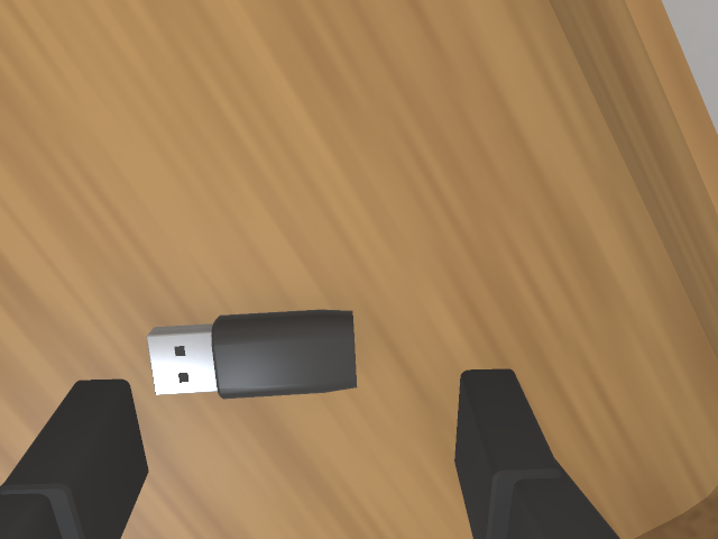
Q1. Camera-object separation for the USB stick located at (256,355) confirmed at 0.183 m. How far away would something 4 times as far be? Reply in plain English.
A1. It works out to 0.732 m.

